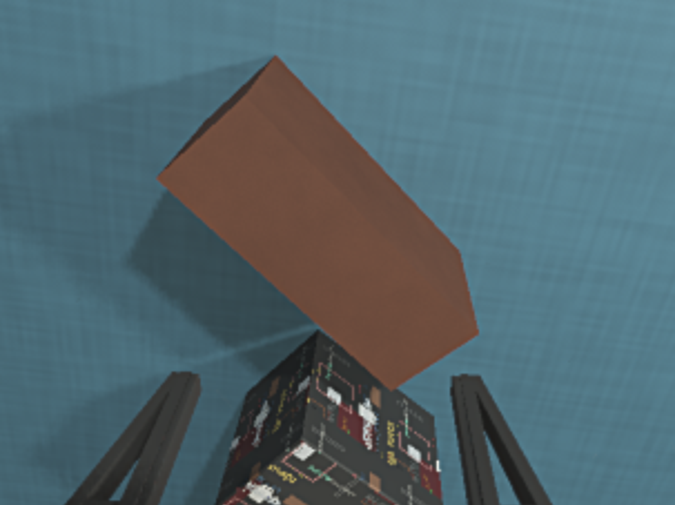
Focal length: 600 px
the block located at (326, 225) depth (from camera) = 21cm
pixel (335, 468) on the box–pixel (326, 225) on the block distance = 11cm
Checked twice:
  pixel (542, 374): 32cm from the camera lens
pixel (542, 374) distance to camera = 32cm
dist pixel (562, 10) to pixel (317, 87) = 10cm
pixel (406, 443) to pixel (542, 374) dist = 8cm
